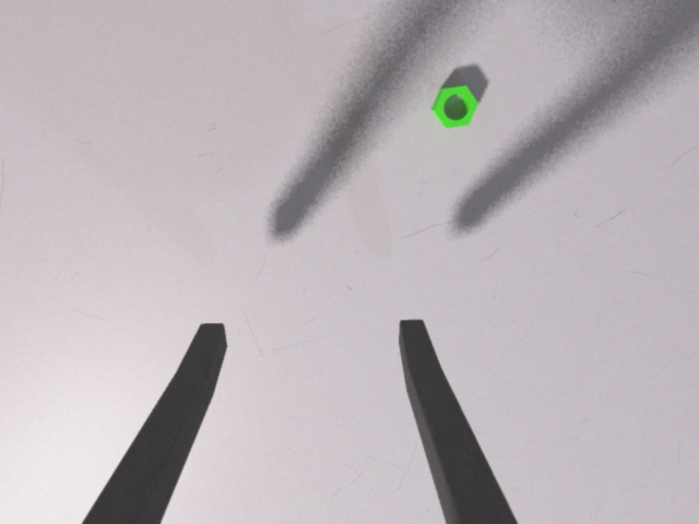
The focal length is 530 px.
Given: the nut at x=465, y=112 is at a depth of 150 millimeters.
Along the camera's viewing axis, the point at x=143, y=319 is 173 millimeters out.
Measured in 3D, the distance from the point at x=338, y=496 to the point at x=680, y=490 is 134 millimeters.
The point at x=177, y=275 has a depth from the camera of 168 millimeters.
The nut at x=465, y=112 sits 150 millimeters from the camera.
